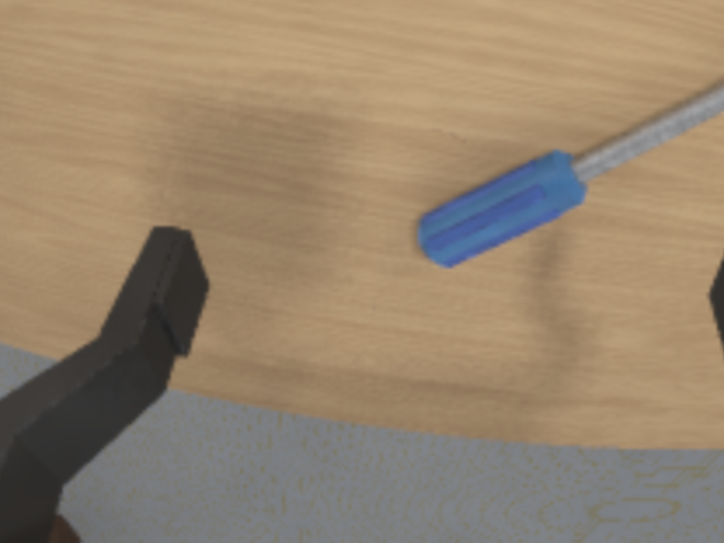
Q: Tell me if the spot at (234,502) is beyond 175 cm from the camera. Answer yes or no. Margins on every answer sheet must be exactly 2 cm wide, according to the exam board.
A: Yes.
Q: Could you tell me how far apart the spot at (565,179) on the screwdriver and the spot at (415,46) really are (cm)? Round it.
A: Roughly 6 cm.
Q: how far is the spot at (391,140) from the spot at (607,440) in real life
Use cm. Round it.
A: 23 cm or so.
